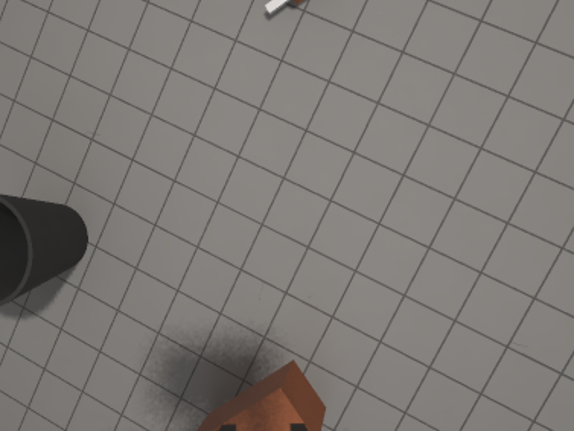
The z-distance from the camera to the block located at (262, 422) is 34.8 cm.
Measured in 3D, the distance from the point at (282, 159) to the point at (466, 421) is 22.2 cm.
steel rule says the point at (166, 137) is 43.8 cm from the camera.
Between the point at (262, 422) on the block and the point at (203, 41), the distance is 28.9 cm.
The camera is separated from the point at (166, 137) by 43.8 cm.
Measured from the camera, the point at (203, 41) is 42.8 cm away.
